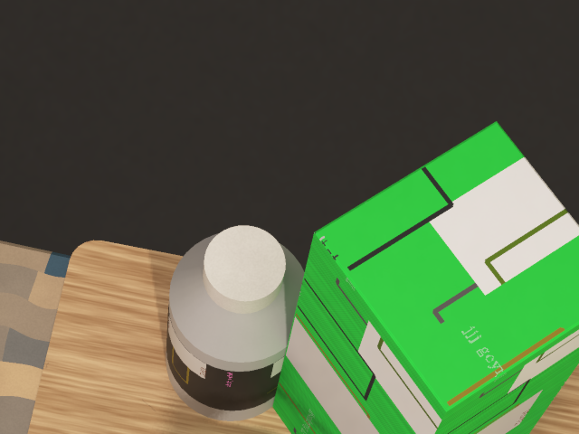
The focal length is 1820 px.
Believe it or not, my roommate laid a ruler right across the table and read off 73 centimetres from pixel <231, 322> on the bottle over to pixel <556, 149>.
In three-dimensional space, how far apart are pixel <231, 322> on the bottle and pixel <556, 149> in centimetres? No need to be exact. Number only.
73
